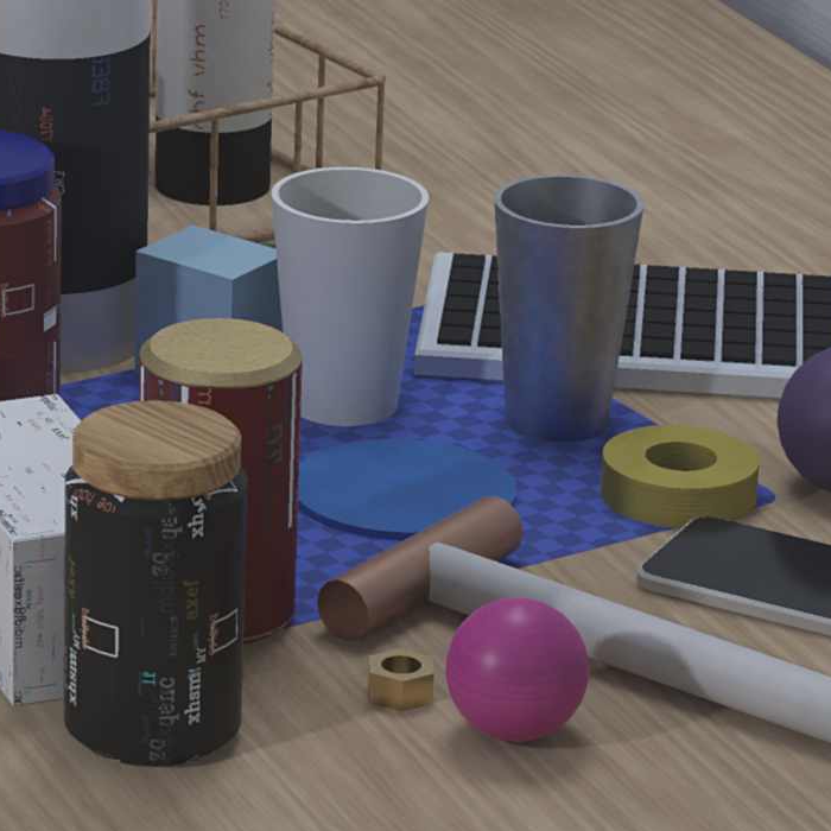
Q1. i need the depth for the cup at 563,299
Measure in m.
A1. ~2.02 meters

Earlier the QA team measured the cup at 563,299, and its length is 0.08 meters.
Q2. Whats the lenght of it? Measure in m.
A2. 0.08 meters

